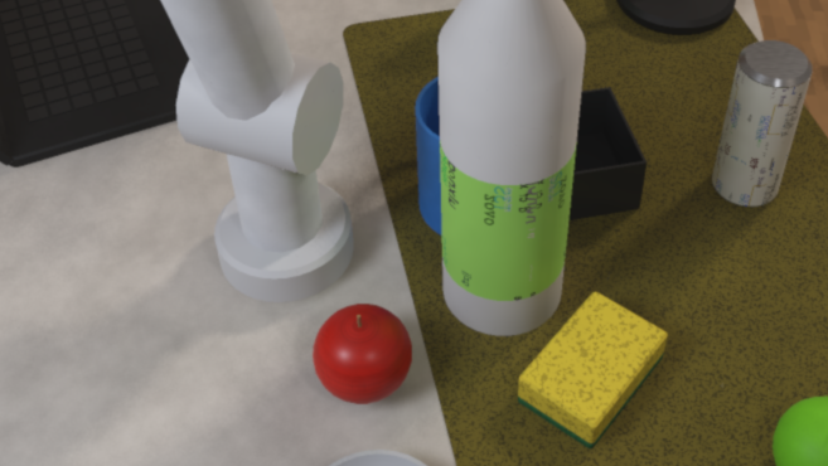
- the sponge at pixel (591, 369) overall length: 96 millimeters.
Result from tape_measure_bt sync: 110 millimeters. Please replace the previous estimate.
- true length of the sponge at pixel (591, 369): 110 millimeters.
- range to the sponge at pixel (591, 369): 822 millimeters.
